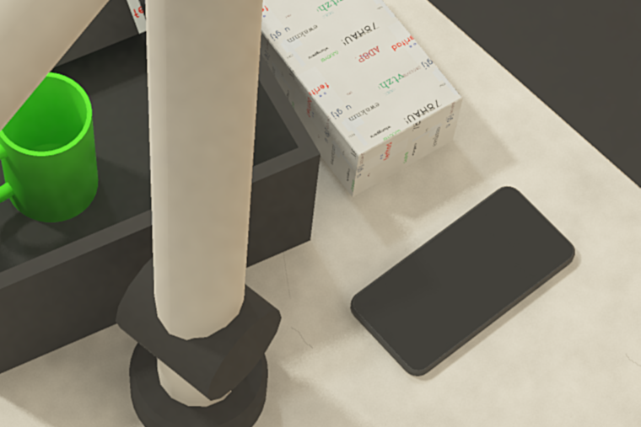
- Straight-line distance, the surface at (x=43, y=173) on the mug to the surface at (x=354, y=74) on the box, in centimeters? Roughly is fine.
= 24
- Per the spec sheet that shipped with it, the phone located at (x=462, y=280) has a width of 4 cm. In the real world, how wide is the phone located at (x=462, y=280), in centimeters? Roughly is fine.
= 4
